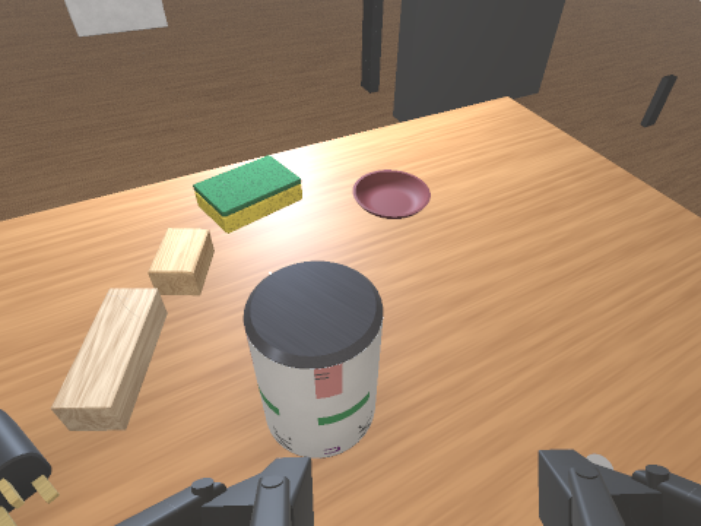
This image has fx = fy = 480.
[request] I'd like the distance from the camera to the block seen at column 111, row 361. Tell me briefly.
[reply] Around 32.8 cm.
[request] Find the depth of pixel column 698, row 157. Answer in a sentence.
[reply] Its depth is about 200.4 cm.
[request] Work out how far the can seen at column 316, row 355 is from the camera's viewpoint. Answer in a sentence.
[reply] I'd estimate 23.5 cm.
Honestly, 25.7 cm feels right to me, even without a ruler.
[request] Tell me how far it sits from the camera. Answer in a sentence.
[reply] It's about 23.5 cm away.
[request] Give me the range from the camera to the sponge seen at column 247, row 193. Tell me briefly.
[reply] Roughly 46.5 cm from the viewpoint.
